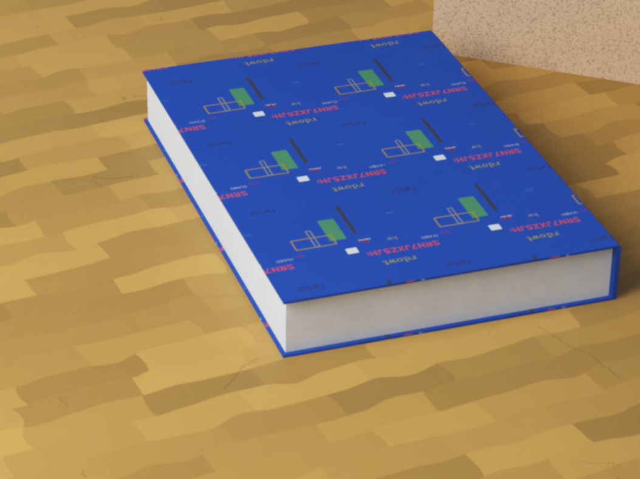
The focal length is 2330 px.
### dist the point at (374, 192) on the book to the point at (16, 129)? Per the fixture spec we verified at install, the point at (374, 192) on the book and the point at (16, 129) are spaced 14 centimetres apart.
14 centimetres

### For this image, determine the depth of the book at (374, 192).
About 70.8 centimetres

